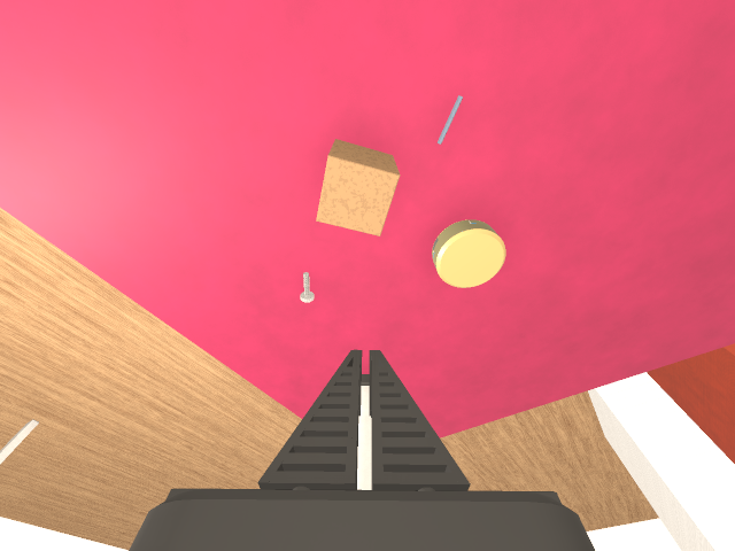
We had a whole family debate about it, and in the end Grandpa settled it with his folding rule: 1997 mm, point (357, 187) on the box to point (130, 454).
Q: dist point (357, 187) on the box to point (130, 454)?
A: 1997 mm.
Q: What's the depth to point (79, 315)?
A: 962 mm.
